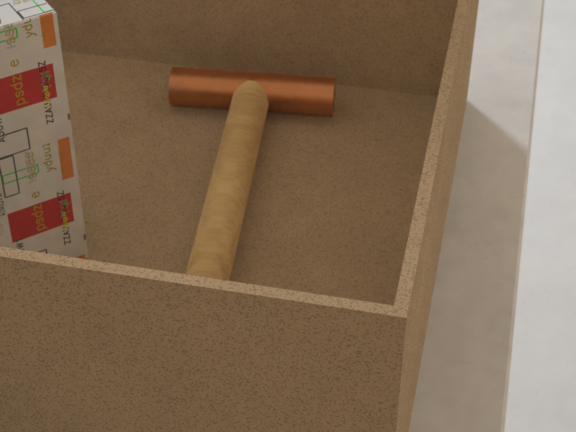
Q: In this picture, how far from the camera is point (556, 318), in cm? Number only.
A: 159.8
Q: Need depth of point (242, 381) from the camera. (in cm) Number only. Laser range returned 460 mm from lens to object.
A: 46
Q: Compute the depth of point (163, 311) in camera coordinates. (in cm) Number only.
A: 44.5
